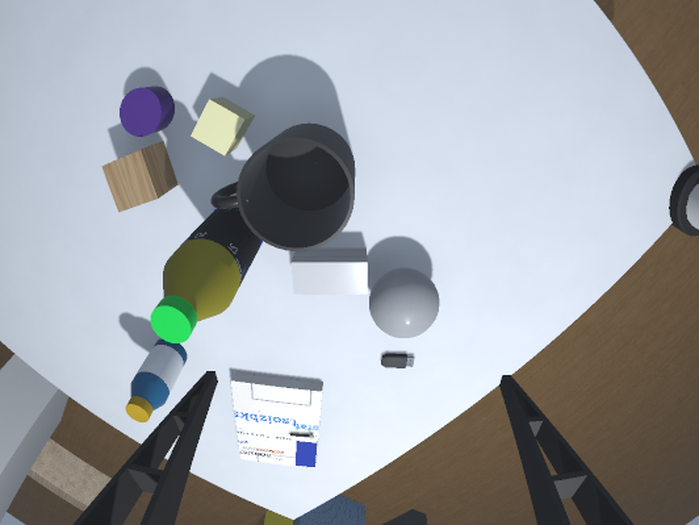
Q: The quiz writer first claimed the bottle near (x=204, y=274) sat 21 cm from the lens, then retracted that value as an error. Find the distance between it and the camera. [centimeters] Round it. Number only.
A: 27
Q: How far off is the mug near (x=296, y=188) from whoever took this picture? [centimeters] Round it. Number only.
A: 39
